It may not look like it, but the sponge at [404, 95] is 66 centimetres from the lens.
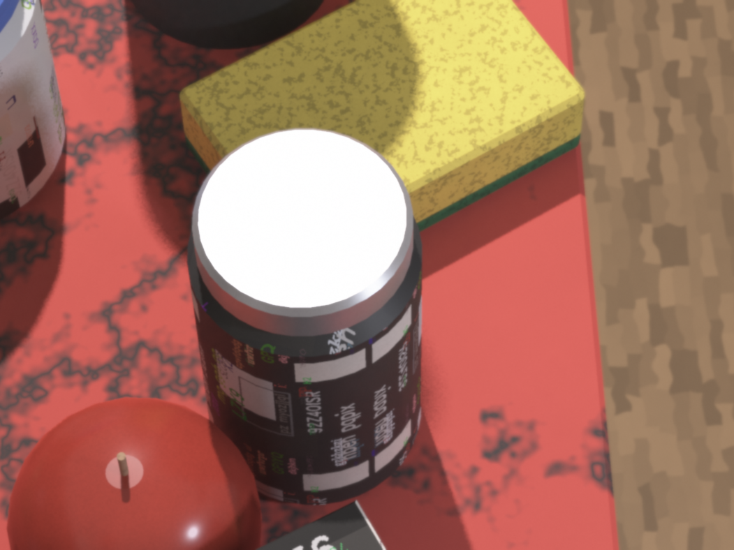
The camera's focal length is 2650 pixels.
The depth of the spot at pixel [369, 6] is 67.4 centimetres.
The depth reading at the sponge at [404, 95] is 66 centimetres.
